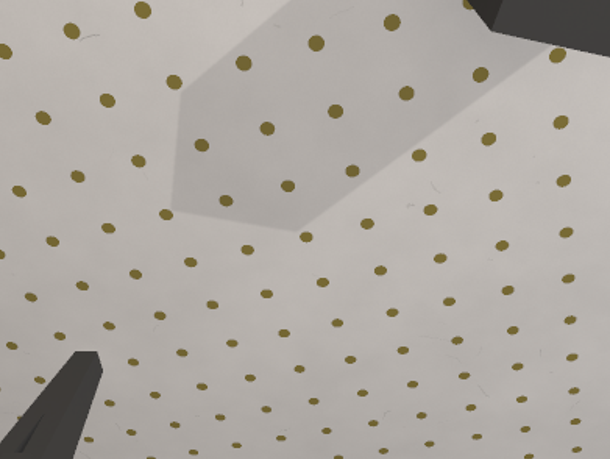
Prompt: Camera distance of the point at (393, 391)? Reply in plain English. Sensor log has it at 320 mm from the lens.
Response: Measured from the camera, the point at (393, 391) is 320 mm away.

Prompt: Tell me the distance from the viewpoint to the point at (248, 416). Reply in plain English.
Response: Seen from the camera, the point at (248, 416) lies at a depth of 335 mm.

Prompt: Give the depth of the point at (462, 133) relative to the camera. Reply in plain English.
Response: The scene depth at the point at (462, 133) is 227 mm.

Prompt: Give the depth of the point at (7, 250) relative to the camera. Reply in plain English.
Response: The distance from the camera to the point at (7, 250) is 267 mm.

